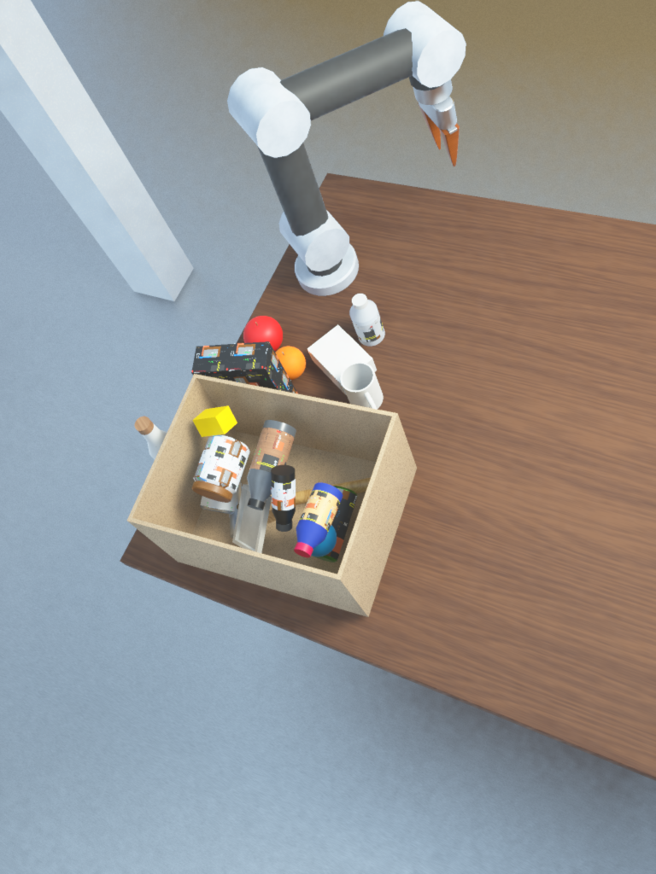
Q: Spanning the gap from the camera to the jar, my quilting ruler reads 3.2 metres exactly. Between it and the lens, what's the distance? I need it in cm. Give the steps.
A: Depth = 320.0 cm (as stated)
So the depth is 320.0 cm.
